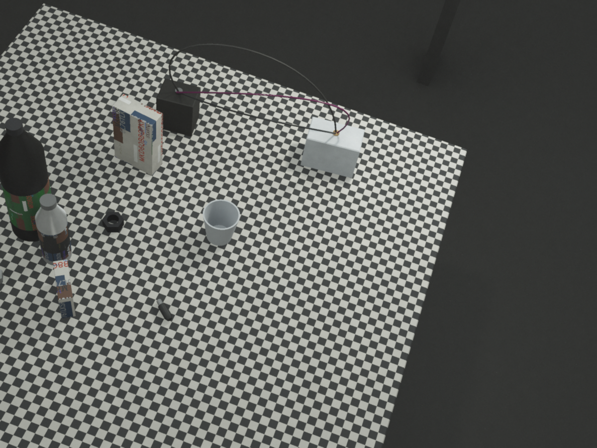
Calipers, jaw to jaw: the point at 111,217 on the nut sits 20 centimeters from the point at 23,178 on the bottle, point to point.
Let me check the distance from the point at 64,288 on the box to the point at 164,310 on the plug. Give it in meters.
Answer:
0.15
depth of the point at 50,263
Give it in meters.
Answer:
1.33
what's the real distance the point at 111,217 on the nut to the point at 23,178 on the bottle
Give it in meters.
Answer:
0.2
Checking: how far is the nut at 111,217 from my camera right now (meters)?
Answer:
1.39
